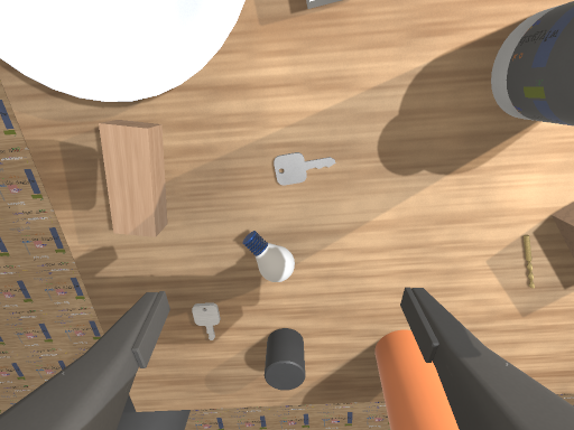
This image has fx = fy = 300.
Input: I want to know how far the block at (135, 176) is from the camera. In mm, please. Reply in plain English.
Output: Along the camera's viewing axis, the block at (135, 176) is 197 millimeters out.
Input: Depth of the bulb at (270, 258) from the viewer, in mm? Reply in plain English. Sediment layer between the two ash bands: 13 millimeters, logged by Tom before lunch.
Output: Relative to the camera, the bulb at (270, 258) sits at a depth of 220 millimeters.
